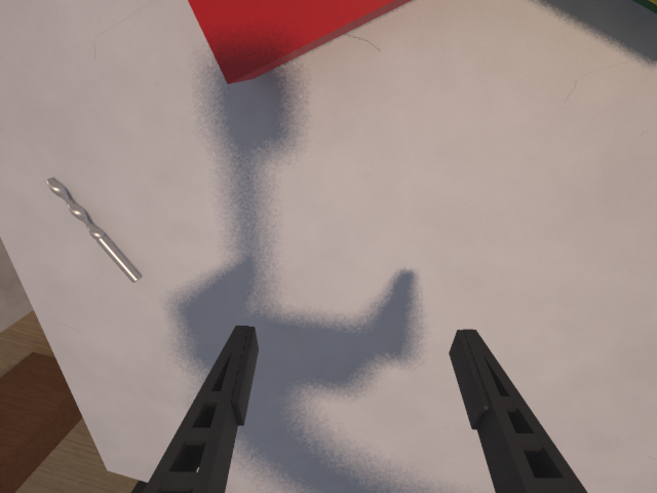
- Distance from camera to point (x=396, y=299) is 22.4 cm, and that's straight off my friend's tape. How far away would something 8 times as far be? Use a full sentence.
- It works out to 179.2 cm.
